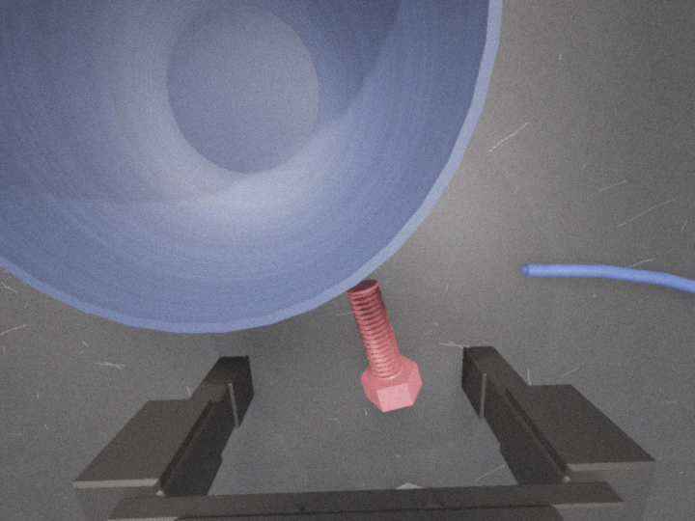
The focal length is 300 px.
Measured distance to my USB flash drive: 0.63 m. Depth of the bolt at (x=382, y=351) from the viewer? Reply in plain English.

It's roughly 0.138 m from the lens.

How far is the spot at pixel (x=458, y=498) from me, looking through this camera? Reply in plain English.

Roughly 0.074 m.

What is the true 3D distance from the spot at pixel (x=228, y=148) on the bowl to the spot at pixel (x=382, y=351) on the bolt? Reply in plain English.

roughly 0.115 m

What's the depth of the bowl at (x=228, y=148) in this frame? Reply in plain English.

Roughly 0.133 m.

